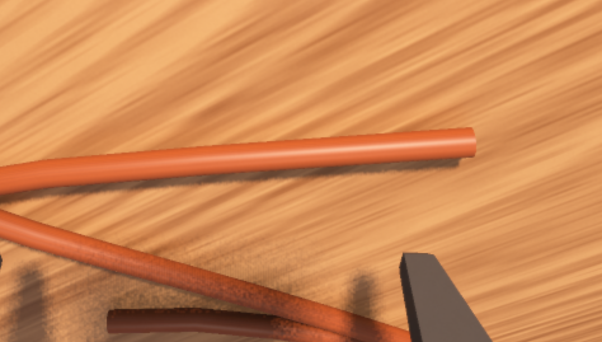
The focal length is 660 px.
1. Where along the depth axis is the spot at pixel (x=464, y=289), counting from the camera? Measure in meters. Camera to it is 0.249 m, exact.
0.249m
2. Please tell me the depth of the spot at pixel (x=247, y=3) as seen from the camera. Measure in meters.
0.162m
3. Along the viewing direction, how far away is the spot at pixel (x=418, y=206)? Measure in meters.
0.217m
